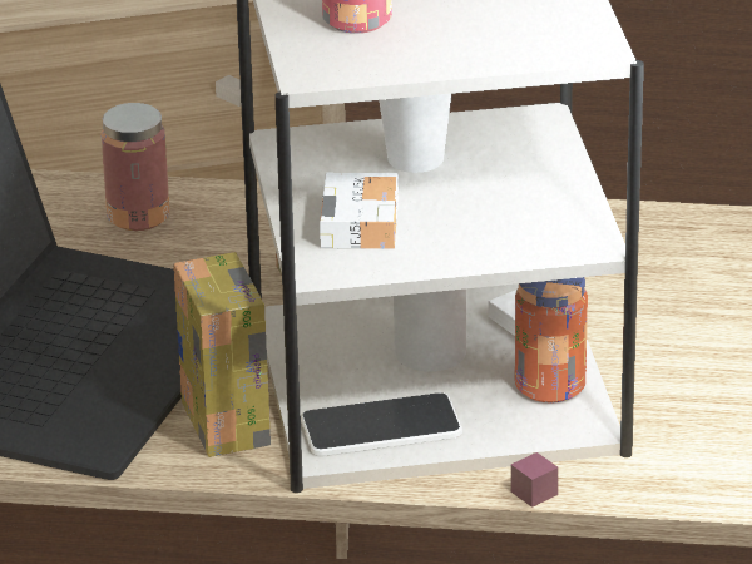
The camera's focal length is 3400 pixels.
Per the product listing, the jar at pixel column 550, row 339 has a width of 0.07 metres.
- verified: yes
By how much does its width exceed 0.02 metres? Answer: 0.05 metres
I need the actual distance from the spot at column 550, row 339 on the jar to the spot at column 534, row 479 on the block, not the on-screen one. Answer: about 0.17 metres
